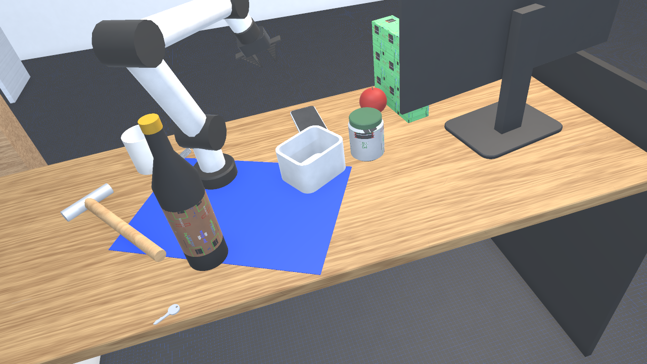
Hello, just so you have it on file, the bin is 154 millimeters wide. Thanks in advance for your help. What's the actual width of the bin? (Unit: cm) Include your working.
Physical size = 15.4 cm, as given
Answer: 15.4 cm
